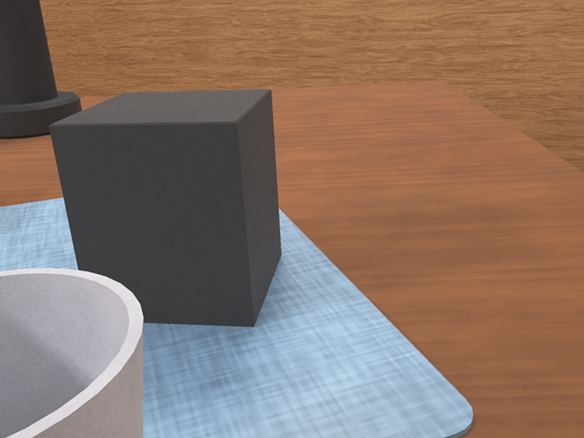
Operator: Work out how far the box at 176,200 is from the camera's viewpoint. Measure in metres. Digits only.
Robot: 0.252
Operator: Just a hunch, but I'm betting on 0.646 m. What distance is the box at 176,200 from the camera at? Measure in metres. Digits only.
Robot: 0.252
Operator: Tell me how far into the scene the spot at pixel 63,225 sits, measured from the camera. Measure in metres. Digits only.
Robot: 0.404
